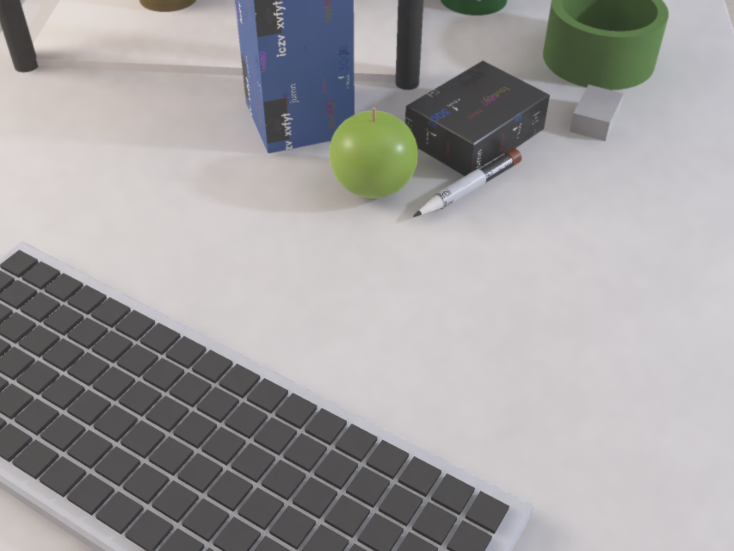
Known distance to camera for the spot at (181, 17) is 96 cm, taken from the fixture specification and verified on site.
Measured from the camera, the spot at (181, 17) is 96 cm away.
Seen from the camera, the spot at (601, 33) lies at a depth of 84.9 cm.
